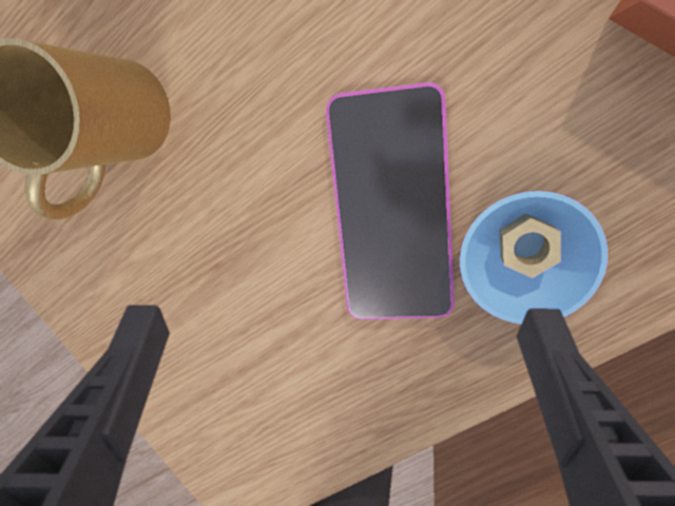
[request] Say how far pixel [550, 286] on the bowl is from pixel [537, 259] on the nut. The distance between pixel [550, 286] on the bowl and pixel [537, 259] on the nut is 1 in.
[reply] I get 1 in.
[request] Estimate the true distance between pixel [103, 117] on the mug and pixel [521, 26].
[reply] 10.3 in
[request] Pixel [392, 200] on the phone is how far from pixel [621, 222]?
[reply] It comes to 6 in.
